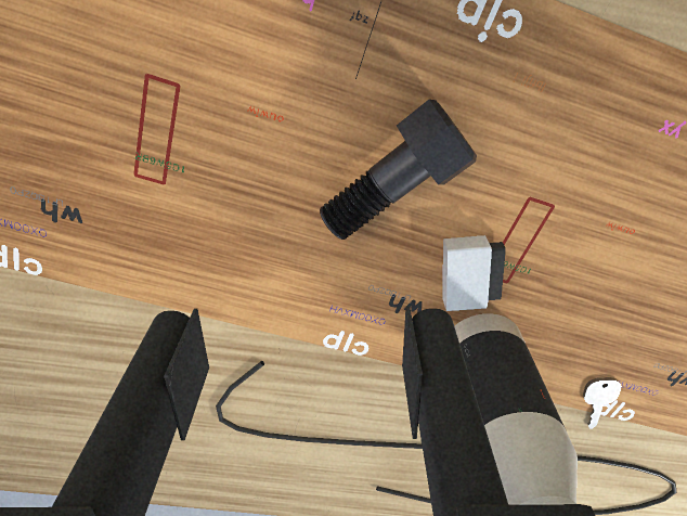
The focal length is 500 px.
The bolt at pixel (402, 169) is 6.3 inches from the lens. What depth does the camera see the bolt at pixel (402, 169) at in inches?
6.3 inches.
